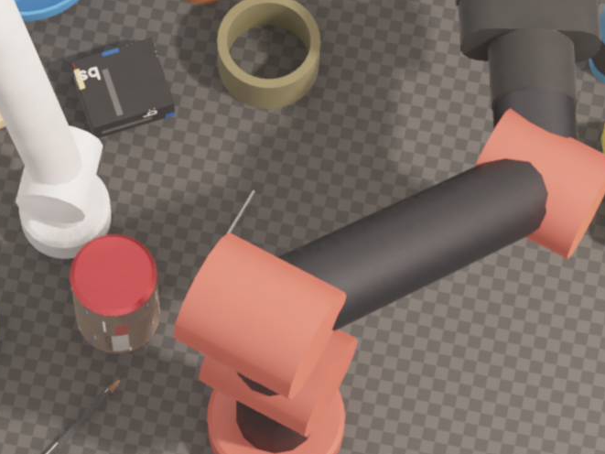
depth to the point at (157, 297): 251 centimeters
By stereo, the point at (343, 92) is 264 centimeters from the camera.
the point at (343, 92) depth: 264 centimeters
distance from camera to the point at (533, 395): 254 centimeters
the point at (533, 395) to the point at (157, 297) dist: 34 centimeters
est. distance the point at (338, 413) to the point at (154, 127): 33 centimeters
